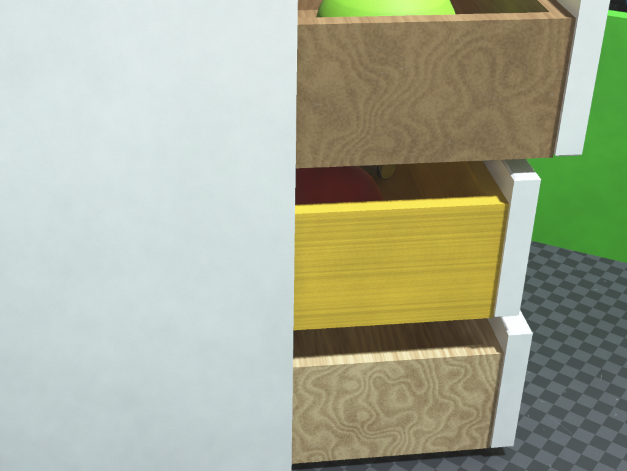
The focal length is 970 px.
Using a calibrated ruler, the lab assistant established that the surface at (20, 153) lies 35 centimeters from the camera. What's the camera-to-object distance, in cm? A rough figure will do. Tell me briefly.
35 centimeters.
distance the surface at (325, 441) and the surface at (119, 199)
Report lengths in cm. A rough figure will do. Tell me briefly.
It comes to 16 centimeters.
